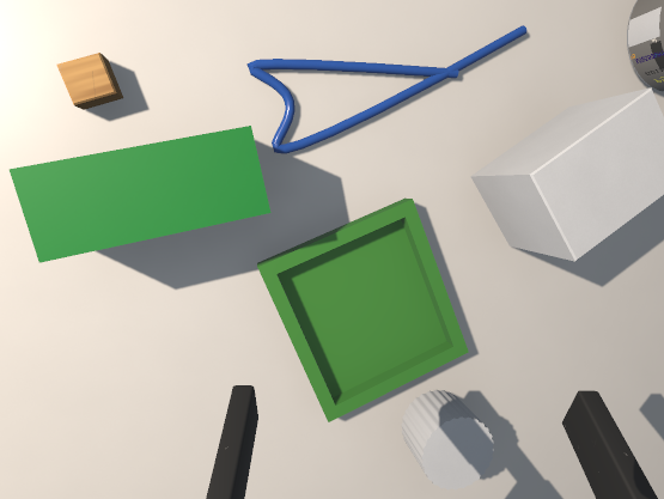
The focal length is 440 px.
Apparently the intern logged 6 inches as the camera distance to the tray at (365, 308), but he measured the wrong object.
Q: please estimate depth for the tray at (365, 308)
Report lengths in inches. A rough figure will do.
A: 10 inches
